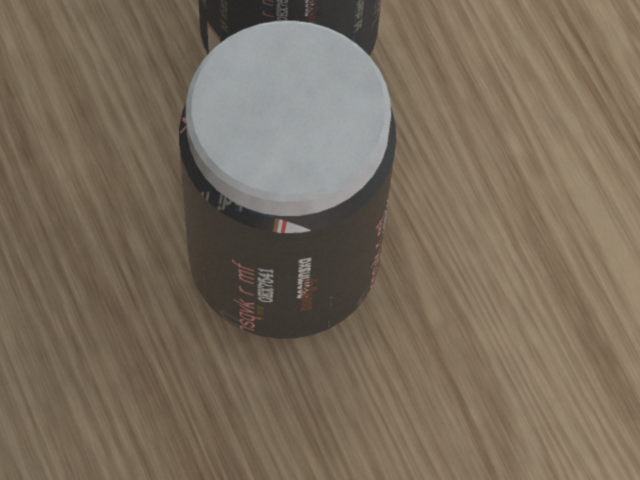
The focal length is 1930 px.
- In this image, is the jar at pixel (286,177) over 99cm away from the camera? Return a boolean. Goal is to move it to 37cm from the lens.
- false
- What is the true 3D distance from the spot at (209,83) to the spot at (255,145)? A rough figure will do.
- 3cm
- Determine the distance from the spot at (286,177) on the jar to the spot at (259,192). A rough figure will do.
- 1cm
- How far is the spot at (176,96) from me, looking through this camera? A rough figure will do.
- 79cm
